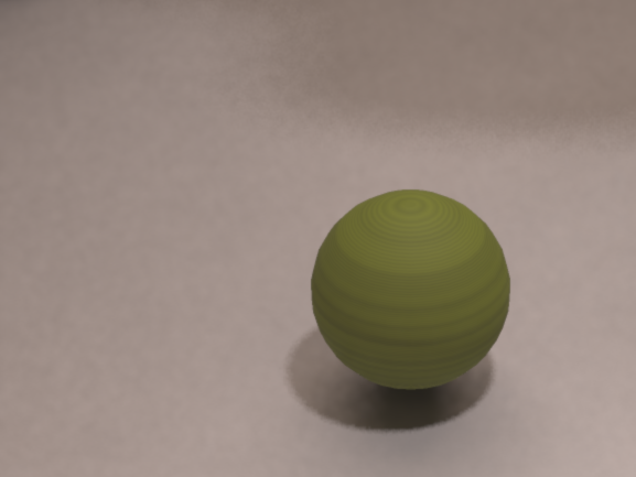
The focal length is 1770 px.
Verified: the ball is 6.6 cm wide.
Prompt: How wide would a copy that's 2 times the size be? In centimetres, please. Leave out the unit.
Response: 13.2

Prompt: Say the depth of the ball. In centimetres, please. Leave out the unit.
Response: 56.8

